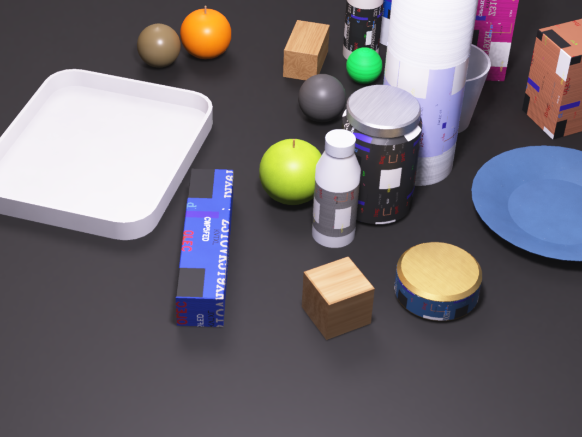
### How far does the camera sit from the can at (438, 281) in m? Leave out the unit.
1.162

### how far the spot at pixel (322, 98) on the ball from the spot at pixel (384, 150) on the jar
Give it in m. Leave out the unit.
0.194

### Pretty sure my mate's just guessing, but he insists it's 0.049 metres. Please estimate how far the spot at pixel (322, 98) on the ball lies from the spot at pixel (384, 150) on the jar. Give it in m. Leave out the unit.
0.194

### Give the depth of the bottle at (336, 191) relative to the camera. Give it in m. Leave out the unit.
1.196

